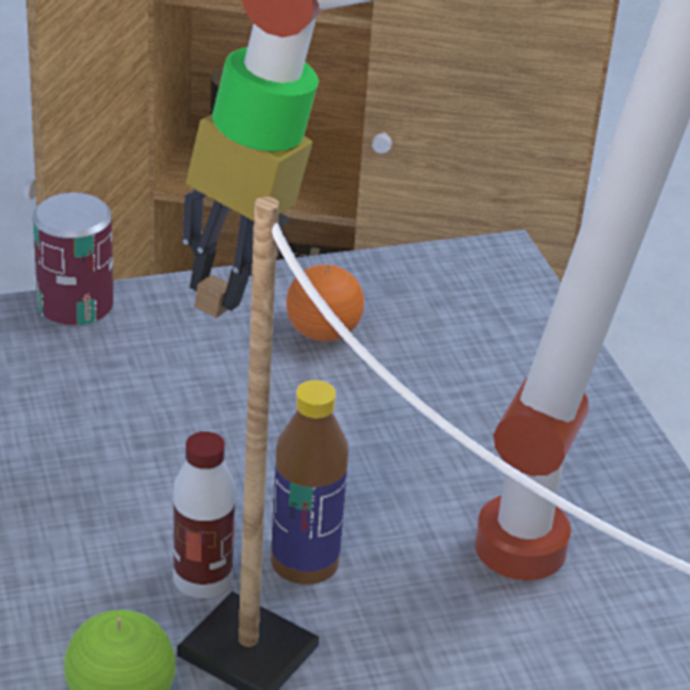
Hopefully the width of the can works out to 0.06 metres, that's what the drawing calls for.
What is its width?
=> 0.07 metres
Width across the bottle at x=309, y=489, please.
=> 0.05 metres
